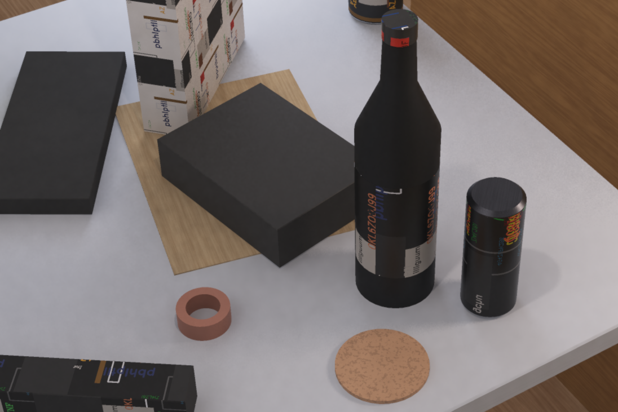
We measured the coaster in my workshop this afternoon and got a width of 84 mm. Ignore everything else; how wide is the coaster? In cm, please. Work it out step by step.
Real size = 8.4 cm (from the question)
Answer: 8.4 cm
